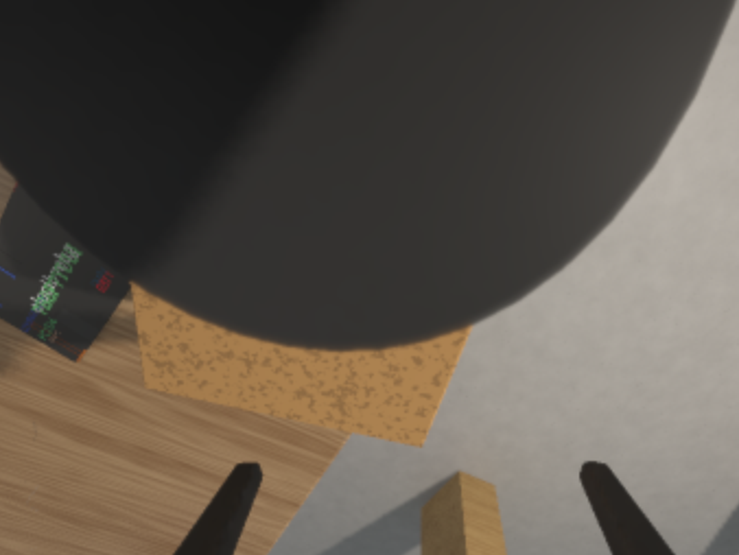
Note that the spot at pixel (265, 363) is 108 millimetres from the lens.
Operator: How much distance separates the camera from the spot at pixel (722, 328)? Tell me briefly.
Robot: The camera is 994 millimetres from the spot at pixel (722, 328).
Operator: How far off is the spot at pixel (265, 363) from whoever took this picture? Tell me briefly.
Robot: That's 108 millimetres.
